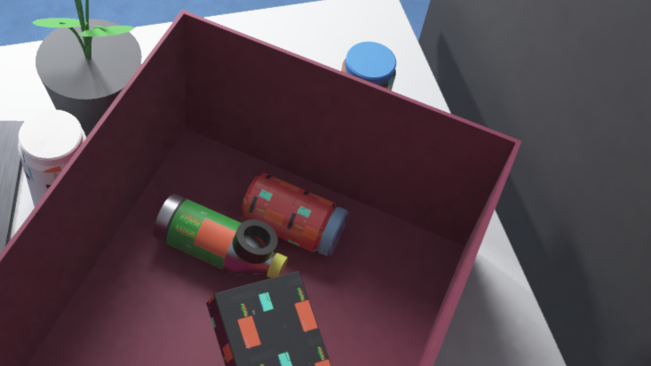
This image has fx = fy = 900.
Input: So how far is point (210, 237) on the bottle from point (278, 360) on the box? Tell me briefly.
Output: Roughly 7.7 inches in a straight line.
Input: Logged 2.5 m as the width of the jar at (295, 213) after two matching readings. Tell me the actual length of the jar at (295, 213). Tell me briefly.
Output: Probably 4.7 inches.
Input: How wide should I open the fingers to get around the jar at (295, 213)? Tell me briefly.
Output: It looks closer to 2.5 inches, so I'd double-check that 2.5 m.
